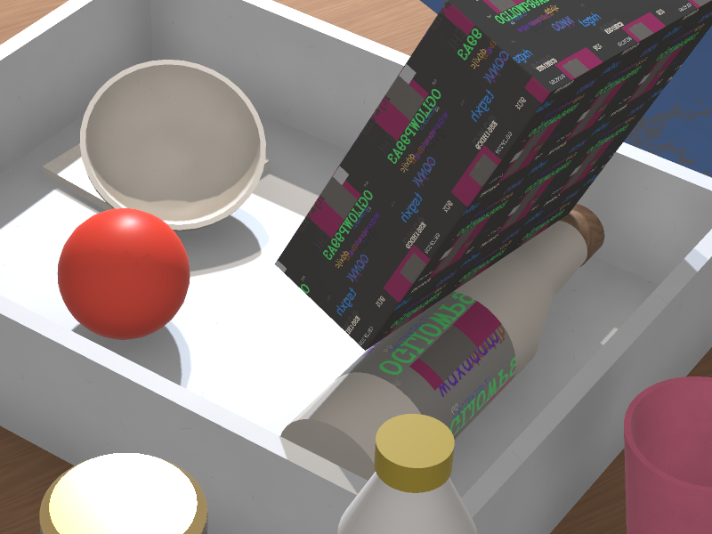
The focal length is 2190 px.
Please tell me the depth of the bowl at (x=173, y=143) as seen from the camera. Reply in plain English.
Around 121.1 cm.
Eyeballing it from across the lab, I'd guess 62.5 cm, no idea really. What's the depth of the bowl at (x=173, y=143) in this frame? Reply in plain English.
Maybe 121.1 cm.
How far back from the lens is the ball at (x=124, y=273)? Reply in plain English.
It's 107.8 cm away.
